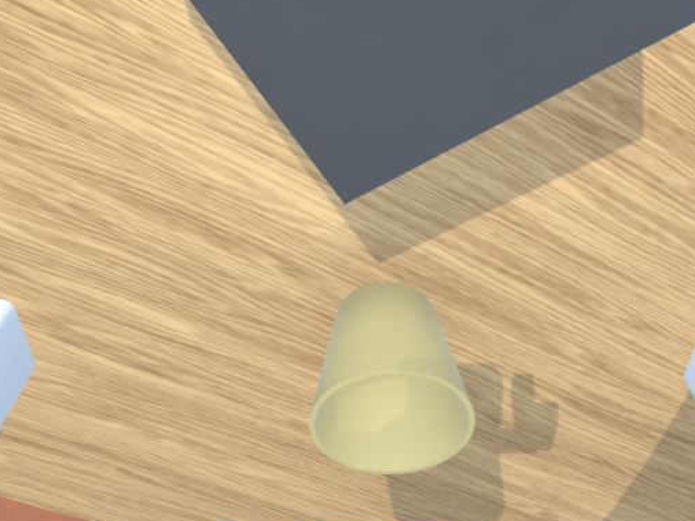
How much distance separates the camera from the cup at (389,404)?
~16.3 in

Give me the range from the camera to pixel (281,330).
~16.9 in

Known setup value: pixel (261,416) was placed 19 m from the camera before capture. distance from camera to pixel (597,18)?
~8.1 in

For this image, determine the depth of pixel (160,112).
~13.2 in

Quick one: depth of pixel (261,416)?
I think there's been a mix-up: it looks like 19.1 in, not 19 m.

